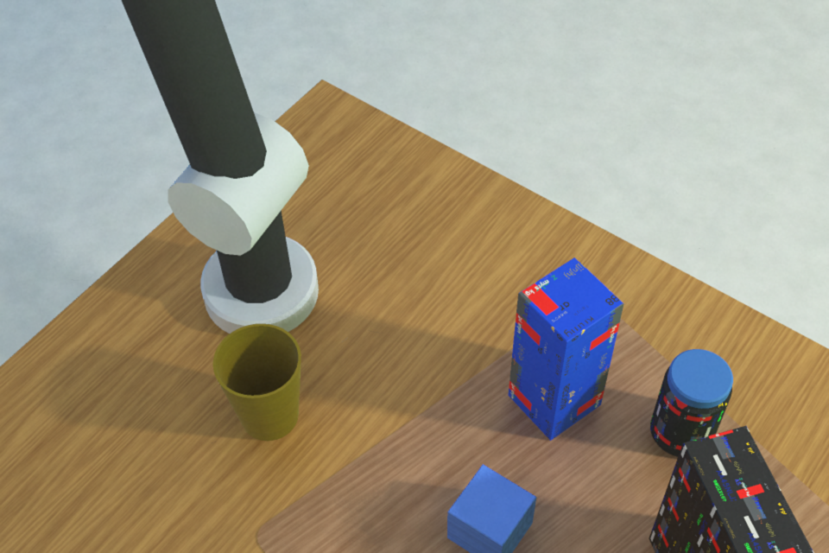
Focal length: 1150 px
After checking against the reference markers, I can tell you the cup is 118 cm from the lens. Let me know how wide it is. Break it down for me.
Depth ≈ 118.0 cm, as given
Endpoints: (229, 400), (301, 360)
Span in the image = √((301 - 229)² + (400 - 360)²) = 82 px
True span = depth × span in the image / focal length = 118.0 × 82 / 1150 = 8.4 cm
